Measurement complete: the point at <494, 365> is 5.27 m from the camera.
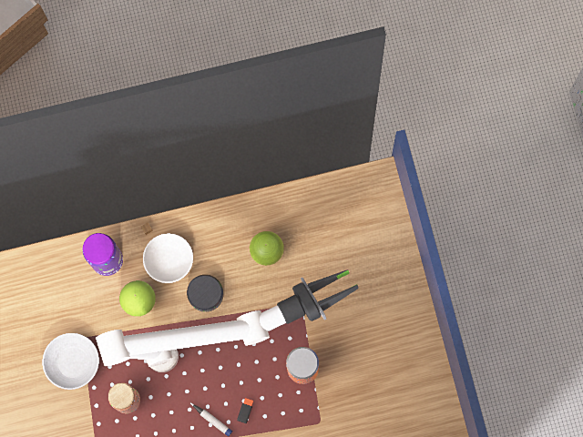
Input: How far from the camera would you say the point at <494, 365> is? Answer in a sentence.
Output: The depth of the point at <494, 365> is 5.27 m.
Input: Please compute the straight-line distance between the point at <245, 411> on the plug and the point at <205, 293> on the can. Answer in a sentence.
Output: The distance from the point at <245, 411> on the plug to the point at <205, 293> on the can is 0.35 m.
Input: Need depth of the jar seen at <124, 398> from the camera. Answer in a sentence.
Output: The depth of the jar seen at <124, 398> is 4.01 m.
